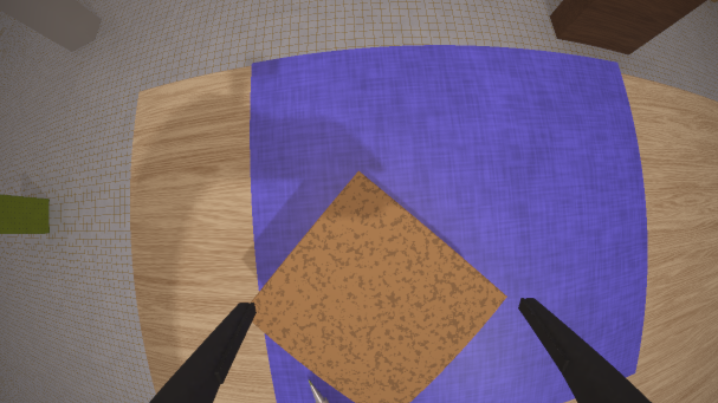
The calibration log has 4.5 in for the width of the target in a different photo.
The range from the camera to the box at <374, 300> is 7.7 in.
